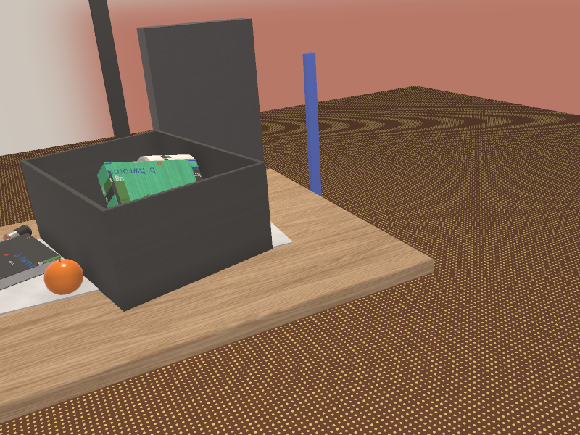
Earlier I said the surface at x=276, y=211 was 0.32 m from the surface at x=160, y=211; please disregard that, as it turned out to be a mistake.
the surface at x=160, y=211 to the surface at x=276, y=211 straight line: 0.39 m
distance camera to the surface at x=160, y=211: 0.86 m
